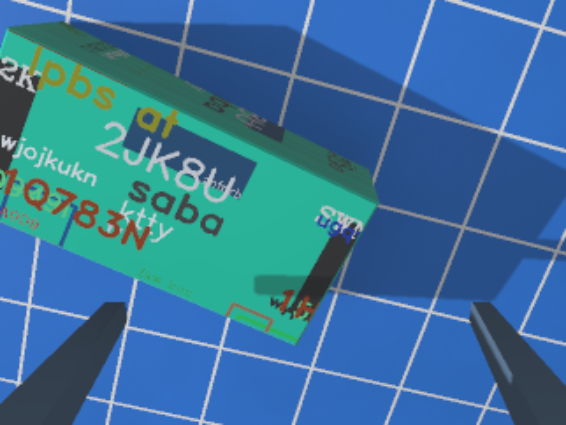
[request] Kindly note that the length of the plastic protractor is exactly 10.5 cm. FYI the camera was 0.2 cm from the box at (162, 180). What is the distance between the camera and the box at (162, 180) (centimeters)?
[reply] About 15.7 cm, going by the photo. Is 0.2 cm a typo?
